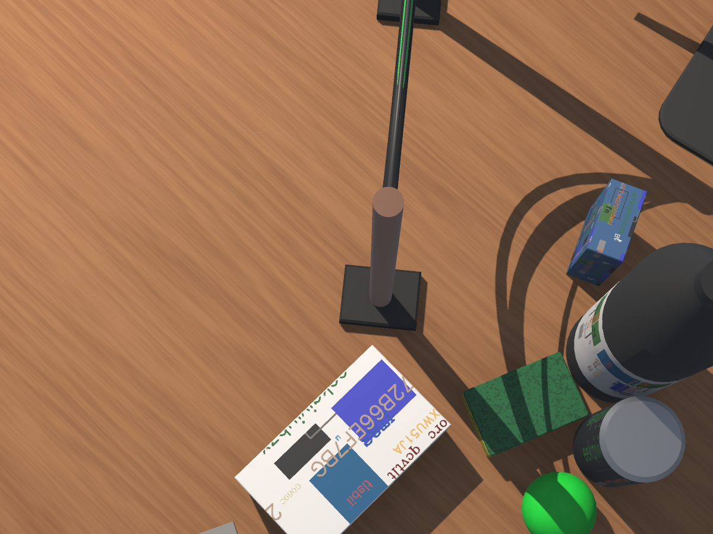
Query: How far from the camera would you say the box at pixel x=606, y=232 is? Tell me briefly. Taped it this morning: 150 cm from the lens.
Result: That's 150 cm.
